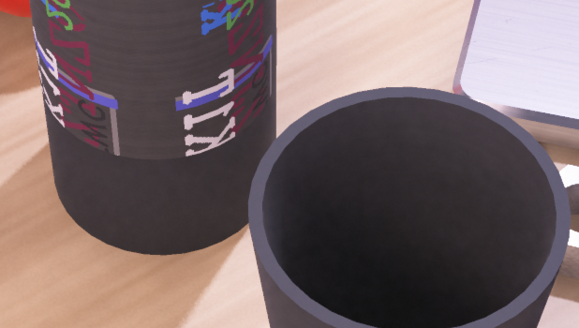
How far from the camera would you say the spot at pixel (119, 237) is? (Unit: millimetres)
Around 537 mm.
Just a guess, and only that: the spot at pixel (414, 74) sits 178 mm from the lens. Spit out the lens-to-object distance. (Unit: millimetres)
Around 579 mm.
